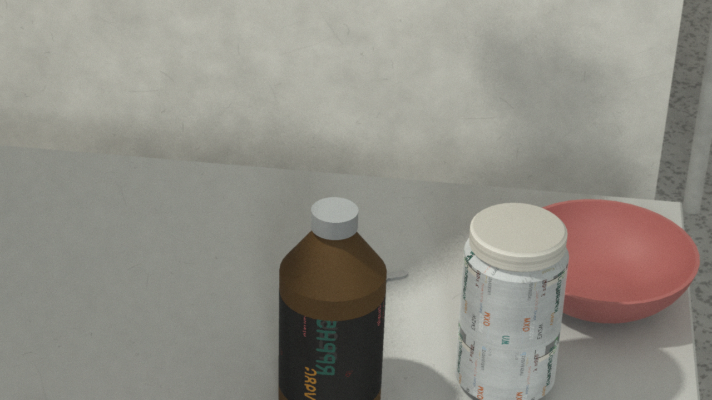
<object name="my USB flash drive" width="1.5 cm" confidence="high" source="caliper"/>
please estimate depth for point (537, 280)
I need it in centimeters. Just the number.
110.8
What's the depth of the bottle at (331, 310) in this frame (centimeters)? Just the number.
108.8
